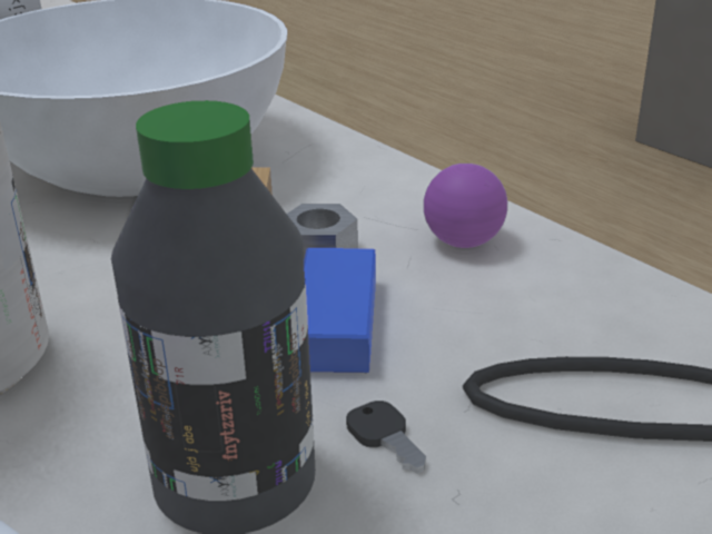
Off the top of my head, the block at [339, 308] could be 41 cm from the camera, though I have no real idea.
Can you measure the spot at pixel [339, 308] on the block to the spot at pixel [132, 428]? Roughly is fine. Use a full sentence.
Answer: The distance from the spot at pixel [339, 308] on the block to the spot at pixel [132, 428] is 9 cm.
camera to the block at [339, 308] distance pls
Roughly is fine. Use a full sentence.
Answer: The distance between the lens and the block at [339, 308] is 36 cm.
